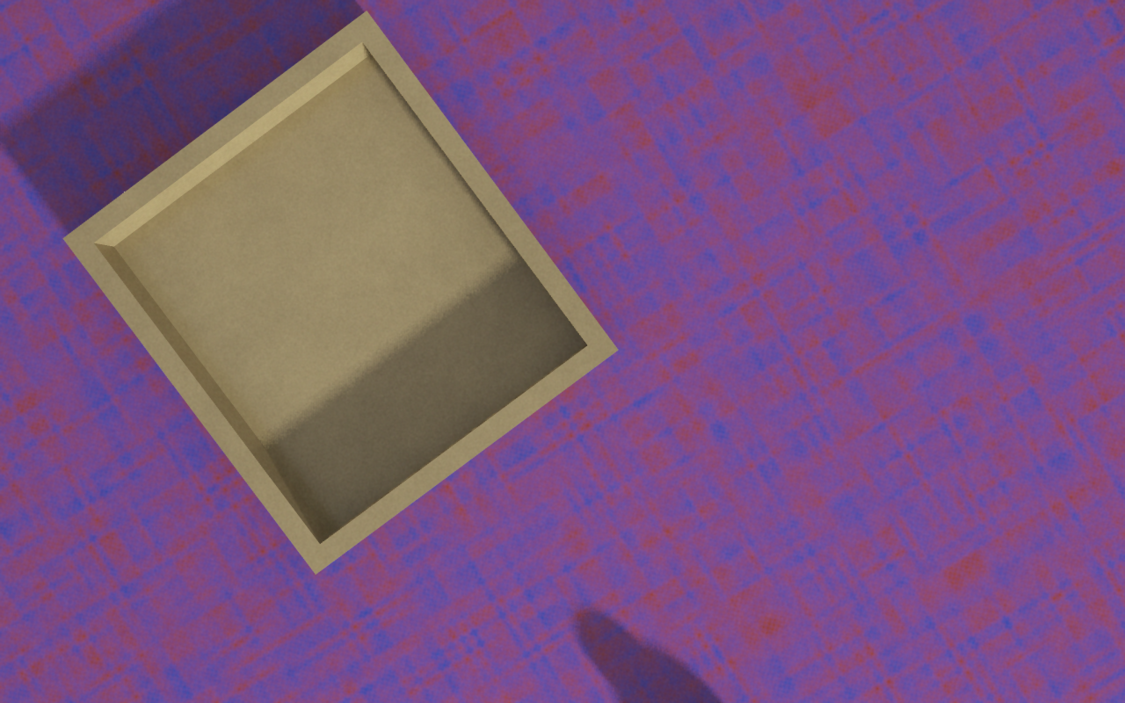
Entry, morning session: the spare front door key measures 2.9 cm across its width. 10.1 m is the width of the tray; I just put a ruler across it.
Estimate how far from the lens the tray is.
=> About 32.1 cm.
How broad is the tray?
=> 10.1 m can't be right. It looks like about 10.1 cm.
